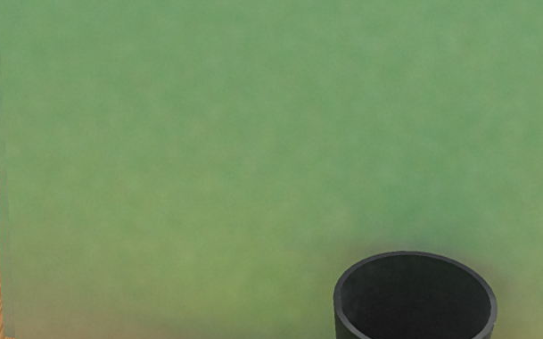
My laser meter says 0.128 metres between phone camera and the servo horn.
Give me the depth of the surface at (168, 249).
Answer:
0.967 metres
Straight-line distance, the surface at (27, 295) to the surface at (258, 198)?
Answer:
0.147 metres
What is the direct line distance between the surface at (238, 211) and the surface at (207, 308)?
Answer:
0.066 metres
